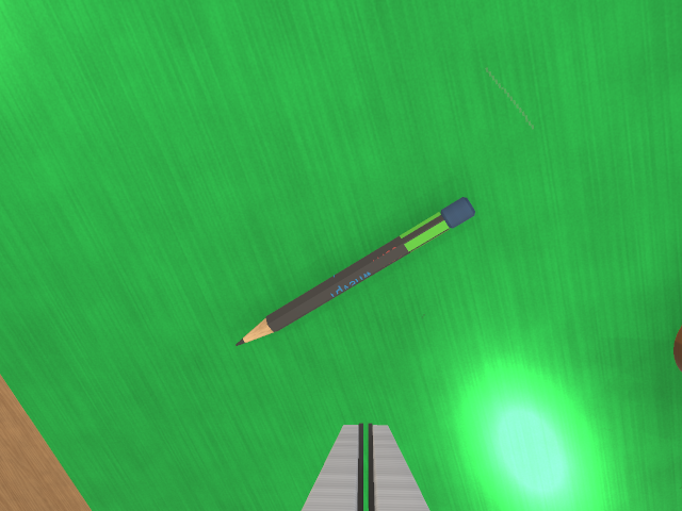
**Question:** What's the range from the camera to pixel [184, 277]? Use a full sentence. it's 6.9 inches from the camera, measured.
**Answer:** The distance from the camera to pixel [184, 277] is 6.9 inches.

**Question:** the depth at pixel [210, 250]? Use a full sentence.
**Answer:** Pixel [210, 250] has a depth from the camera of 6.7 inches.

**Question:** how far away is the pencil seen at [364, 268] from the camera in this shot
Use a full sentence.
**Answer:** Measured from the camera, the pencil seen at [364, 268] is 6.5 inches away.

